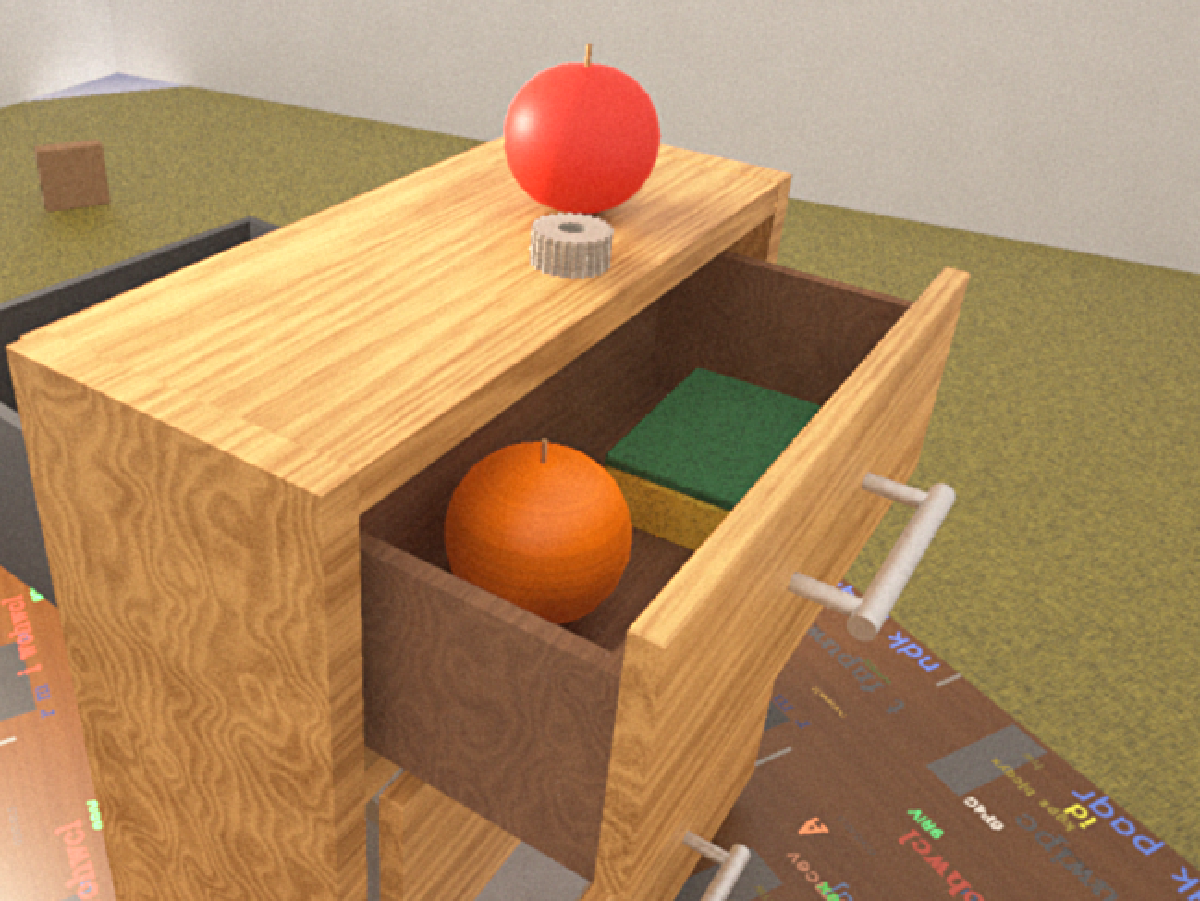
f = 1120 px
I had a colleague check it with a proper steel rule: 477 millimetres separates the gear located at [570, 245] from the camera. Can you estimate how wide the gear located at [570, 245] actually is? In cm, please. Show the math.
Depth ≈ 47.7 cm (given)
Edges: (532, 243), (611, 249)
Span in the image = sqrt((611 - 532)^2 + (249 - 243)^2) = 79 px
Actual span = depth * span in the image / focal length = 47.7 * 79 / 1120 = 3.4 cm
